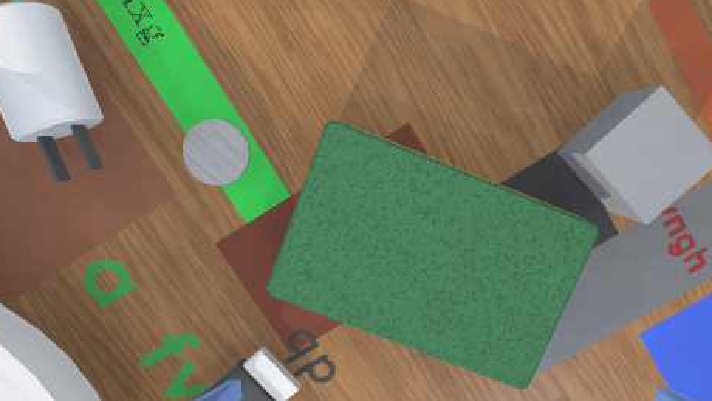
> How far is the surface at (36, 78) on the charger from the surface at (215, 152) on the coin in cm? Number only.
5.8
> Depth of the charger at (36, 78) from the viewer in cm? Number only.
17.8
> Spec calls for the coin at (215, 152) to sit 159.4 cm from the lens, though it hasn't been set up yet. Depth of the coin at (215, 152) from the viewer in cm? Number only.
19.8
